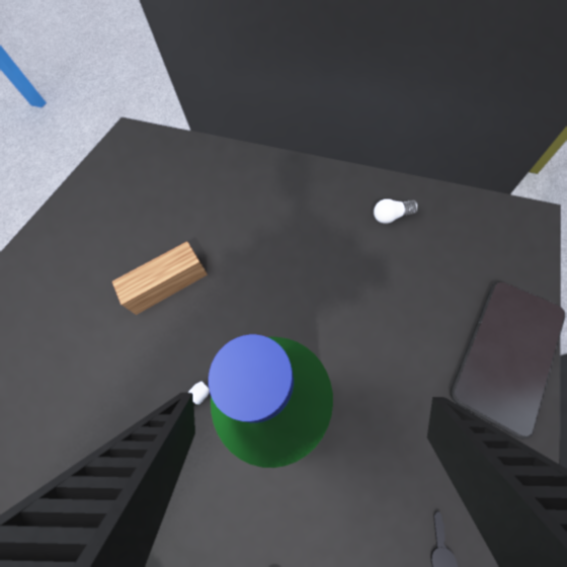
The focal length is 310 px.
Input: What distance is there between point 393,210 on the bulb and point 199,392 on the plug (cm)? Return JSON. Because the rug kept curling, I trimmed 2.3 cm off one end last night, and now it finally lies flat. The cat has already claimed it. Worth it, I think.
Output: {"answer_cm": 29.7}
